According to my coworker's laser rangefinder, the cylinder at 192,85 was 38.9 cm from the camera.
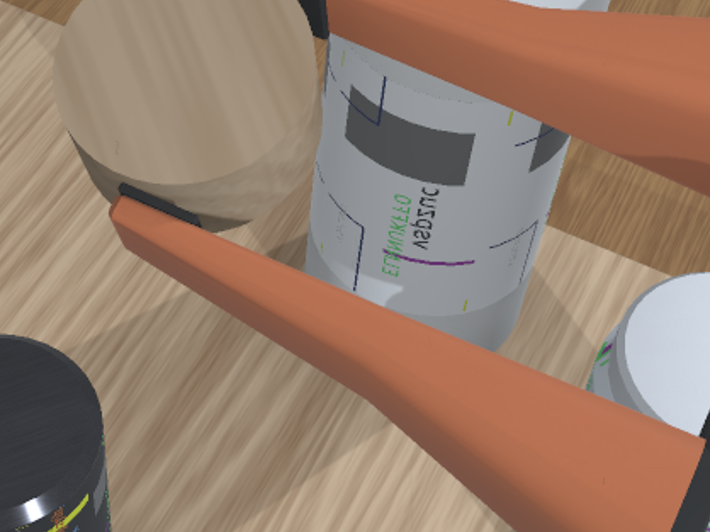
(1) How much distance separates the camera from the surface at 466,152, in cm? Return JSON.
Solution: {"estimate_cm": 68}
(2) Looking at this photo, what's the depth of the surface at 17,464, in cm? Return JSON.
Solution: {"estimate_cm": 58}
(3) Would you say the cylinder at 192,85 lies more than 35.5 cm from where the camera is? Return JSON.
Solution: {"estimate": true}
